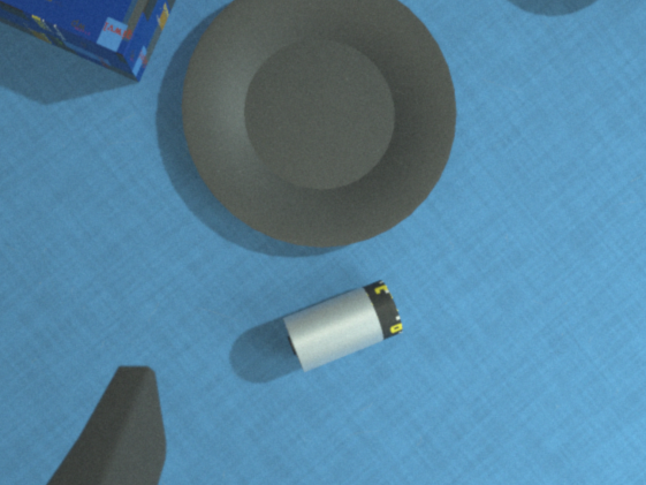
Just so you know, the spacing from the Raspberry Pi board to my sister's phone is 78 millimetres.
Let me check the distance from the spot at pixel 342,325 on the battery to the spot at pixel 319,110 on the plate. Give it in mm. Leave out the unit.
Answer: 130
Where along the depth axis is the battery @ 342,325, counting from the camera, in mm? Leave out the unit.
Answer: 377
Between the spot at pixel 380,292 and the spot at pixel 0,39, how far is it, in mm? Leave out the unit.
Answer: 262
